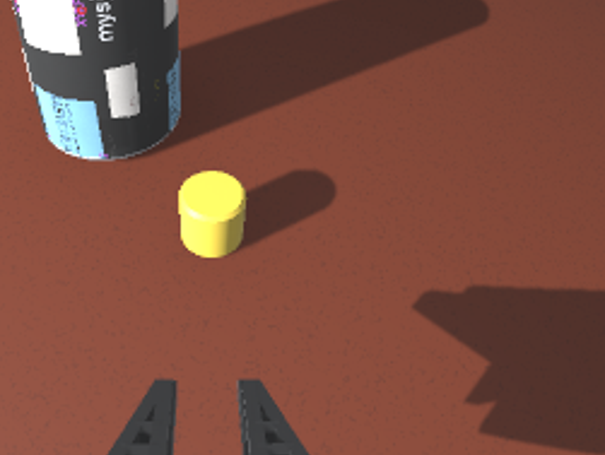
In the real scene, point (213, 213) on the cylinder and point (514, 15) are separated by 12.5 inches, point to point.
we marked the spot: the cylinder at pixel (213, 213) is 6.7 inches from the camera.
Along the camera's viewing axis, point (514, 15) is 14.4 inches out.
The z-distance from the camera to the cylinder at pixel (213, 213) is 6.7 inches.
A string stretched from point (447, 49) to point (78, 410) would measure 11.7 inches.
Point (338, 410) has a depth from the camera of 6.3 inches.
